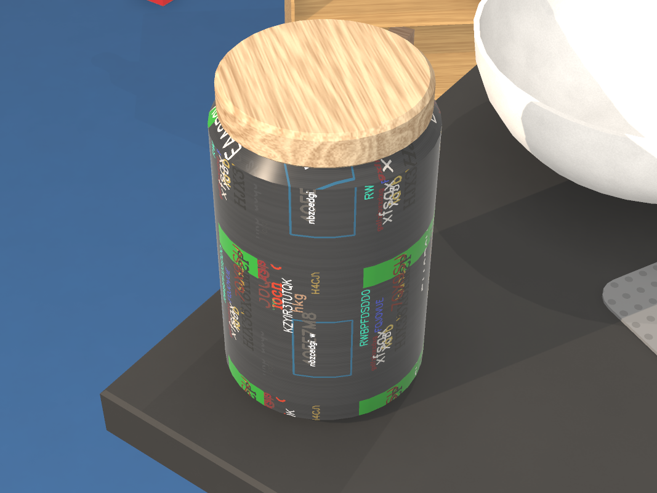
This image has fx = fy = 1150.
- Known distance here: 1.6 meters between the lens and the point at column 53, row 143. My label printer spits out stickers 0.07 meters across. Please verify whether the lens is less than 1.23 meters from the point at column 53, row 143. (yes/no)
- no
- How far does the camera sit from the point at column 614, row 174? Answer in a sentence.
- The camera is 0.43 meters from the point at column 614, row 174.
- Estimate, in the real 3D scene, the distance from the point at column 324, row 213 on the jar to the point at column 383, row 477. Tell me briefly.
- Straight line: 0.1 meters.
